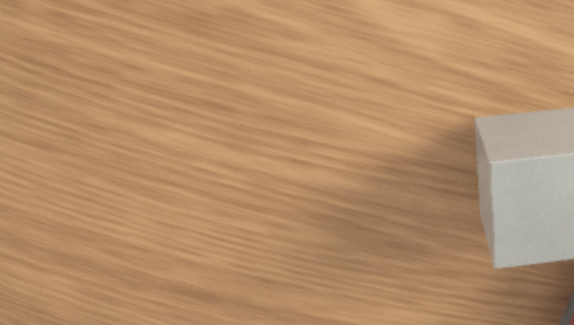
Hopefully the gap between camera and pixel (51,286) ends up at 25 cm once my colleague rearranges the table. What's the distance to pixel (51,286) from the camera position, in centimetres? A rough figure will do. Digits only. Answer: 26
